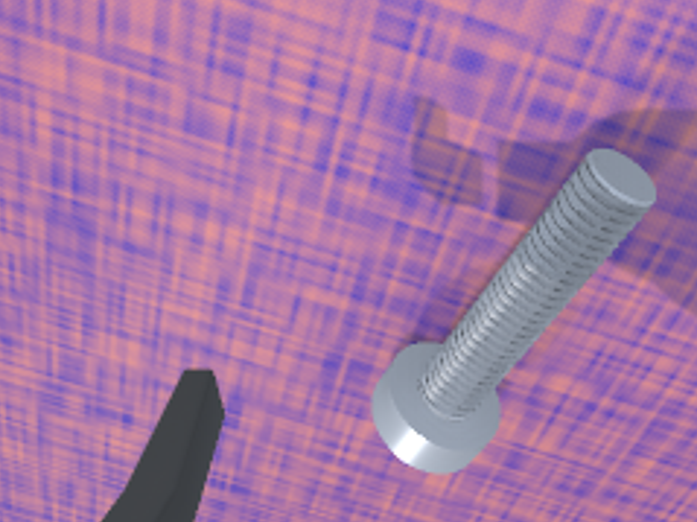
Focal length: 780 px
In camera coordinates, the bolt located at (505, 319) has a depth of 203 mm.
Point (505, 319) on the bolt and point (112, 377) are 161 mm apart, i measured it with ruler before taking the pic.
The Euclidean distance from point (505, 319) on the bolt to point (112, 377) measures 161 mm.
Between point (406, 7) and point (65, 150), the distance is 112 mm.
